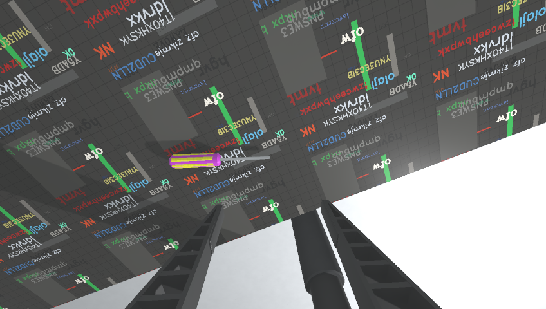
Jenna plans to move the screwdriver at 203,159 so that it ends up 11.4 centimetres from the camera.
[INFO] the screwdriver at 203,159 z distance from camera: 31.3 centimetres
